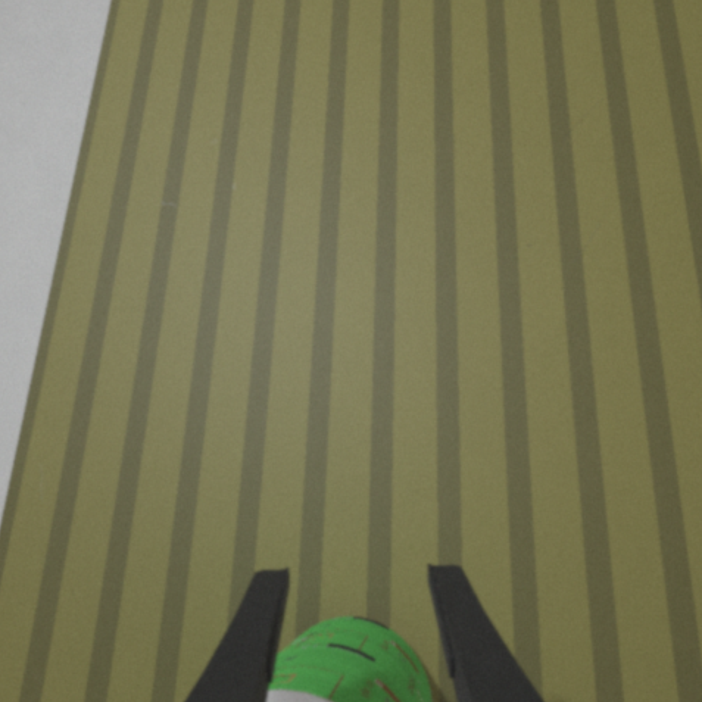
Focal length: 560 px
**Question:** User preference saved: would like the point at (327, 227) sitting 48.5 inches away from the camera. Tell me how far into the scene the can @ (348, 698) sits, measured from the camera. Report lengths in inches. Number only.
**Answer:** 5.3

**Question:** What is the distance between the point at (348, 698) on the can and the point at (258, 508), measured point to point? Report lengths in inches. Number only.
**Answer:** 5.3

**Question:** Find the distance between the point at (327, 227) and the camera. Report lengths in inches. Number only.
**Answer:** 11.8

